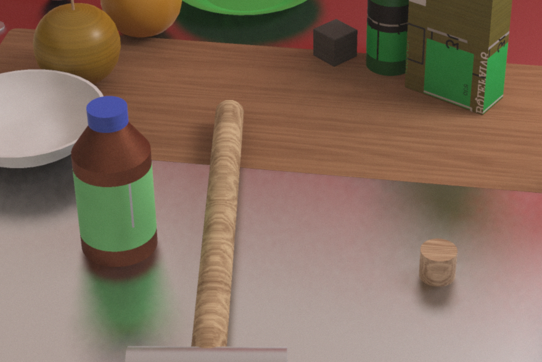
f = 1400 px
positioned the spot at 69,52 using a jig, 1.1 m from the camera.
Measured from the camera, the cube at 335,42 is 1.15 m away.
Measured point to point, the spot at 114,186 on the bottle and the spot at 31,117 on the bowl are 0.21 m apart.
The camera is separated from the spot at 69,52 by 1.1 m.
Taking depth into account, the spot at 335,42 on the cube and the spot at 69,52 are 0.22 m apart.
